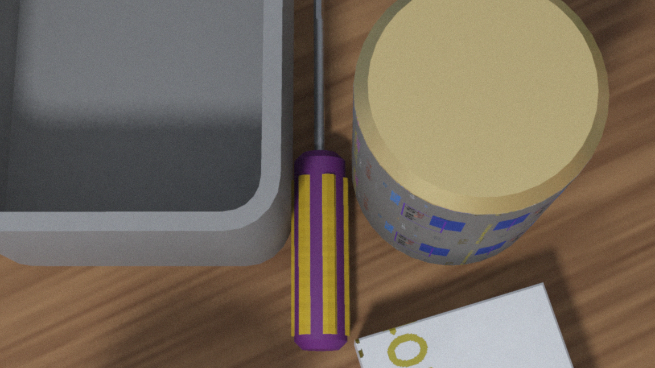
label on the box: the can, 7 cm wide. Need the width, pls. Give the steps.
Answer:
Real size = 7.0 cm, as given
Answer: 7.0 cm
